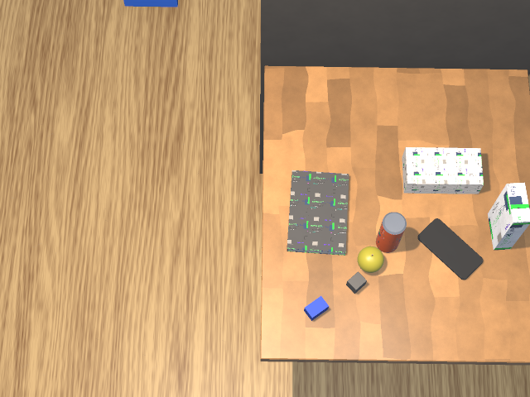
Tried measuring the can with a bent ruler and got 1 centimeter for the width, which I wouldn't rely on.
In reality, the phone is 7 centimeters wide.
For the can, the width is 5 centimeters.
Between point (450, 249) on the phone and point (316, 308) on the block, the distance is 34 centimeters.
